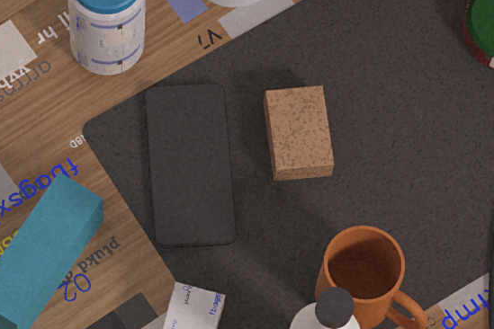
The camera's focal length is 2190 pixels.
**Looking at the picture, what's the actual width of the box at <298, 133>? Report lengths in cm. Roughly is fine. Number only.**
6

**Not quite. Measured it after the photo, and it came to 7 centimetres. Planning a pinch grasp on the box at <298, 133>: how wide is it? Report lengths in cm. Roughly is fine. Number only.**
7

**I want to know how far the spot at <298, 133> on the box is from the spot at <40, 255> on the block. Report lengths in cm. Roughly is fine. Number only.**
34

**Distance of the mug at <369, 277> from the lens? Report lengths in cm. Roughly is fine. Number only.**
251

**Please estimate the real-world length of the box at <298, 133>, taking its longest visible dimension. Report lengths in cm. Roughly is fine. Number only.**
11

